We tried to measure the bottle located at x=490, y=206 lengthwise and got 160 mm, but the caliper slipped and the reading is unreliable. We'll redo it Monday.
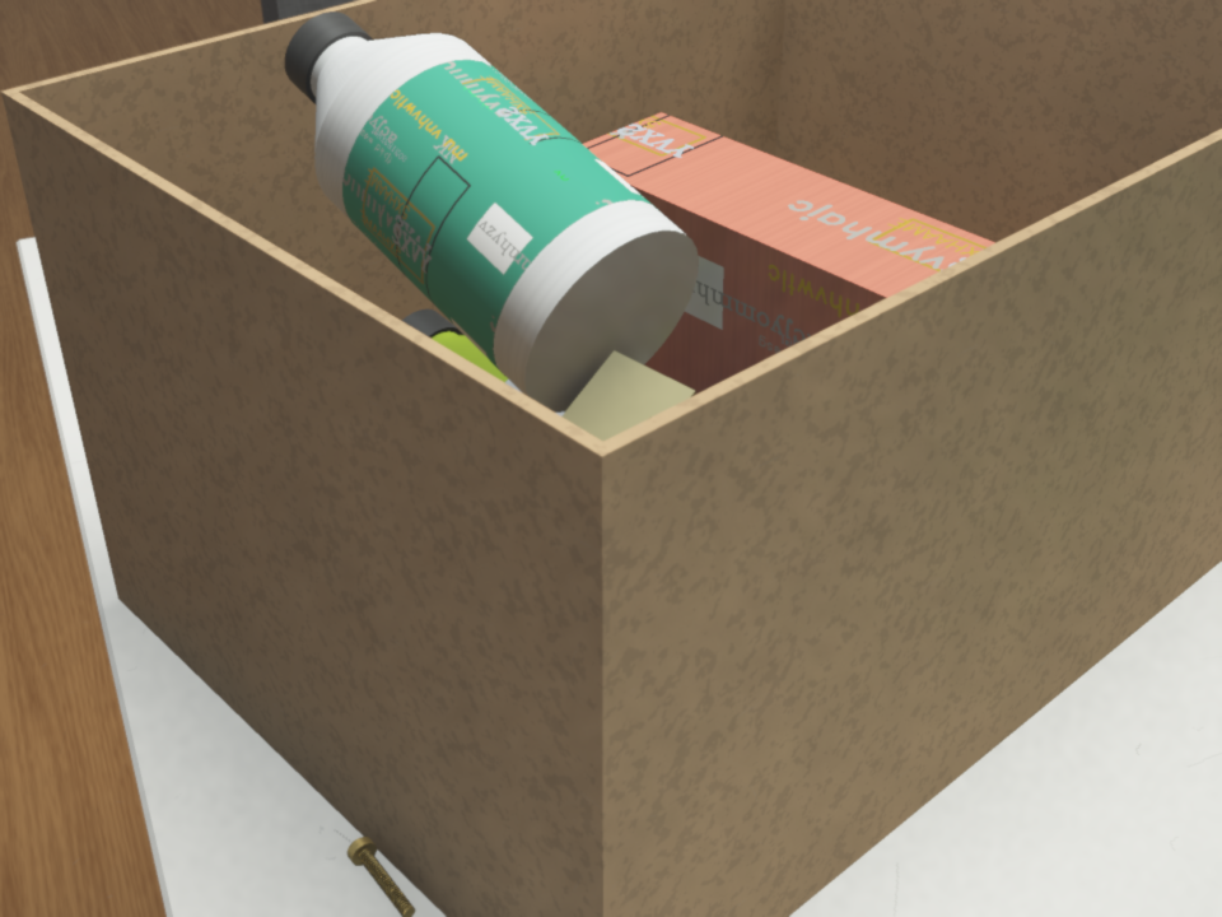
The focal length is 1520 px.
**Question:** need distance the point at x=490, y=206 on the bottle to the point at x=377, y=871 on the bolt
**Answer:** roughly 224 mm

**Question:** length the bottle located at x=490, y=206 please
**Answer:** roughly 164 mm

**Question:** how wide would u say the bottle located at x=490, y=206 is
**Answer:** roughly 66 mm

